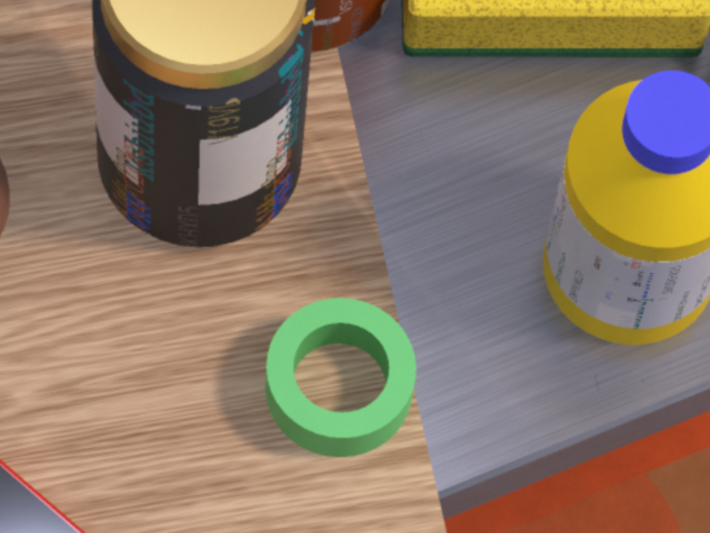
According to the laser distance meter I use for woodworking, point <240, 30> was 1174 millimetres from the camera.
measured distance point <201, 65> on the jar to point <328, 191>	147 millimetres
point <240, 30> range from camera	1174 millimetres
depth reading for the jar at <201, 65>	1169 millimetres
